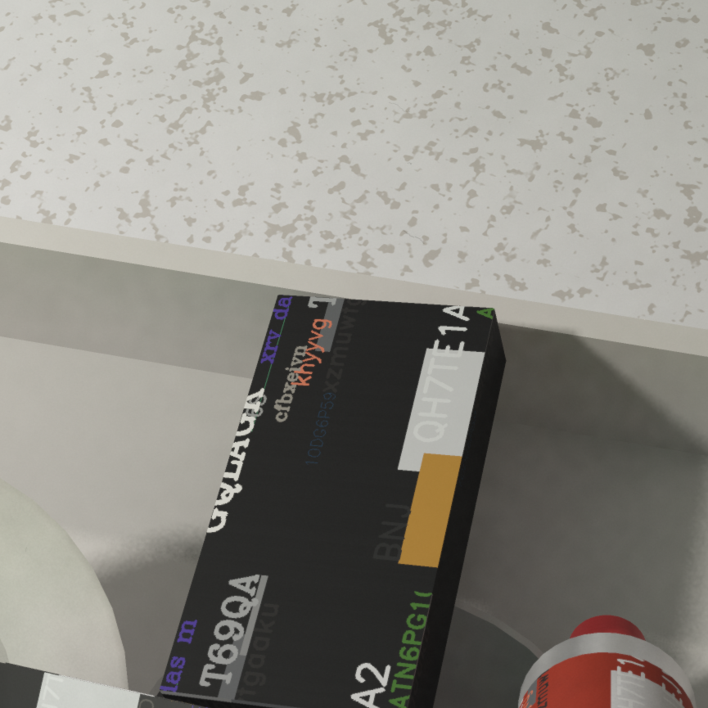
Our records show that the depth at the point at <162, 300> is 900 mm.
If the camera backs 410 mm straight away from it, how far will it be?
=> 1310 mm
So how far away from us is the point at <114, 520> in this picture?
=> around 891 mm
